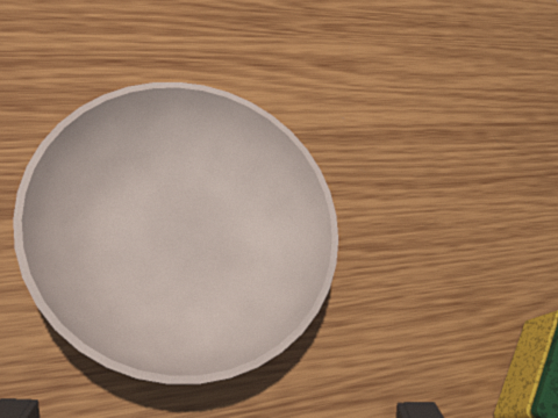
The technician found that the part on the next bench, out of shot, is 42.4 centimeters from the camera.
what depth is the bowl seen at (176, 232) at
26.6 centimeters
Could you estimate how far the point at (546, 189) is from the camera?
34.5 centimeters
